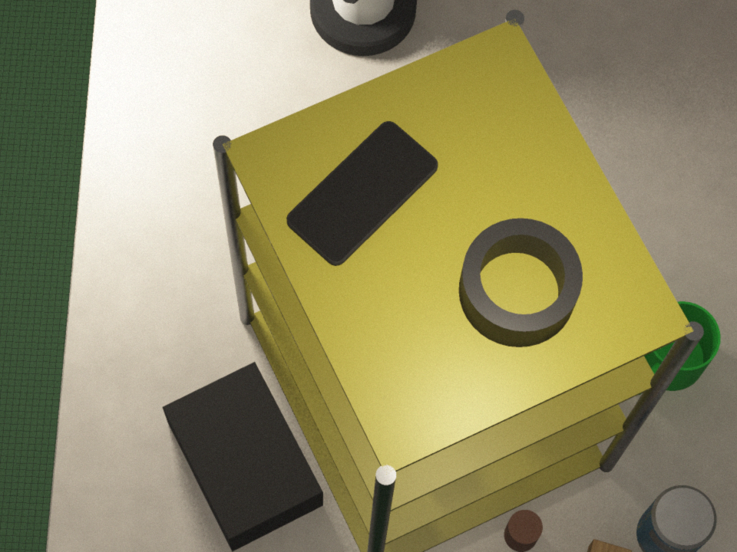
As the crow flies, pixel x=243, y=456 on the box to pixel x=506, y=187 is 0.55 meters.
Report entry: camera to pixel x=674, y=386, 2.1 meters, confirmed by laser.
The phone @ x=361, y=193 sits 1.62 meters from the camera.
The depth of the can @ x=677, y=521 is 1.96 meters.
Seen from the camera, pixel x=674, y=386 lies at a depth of 2.1 meters.
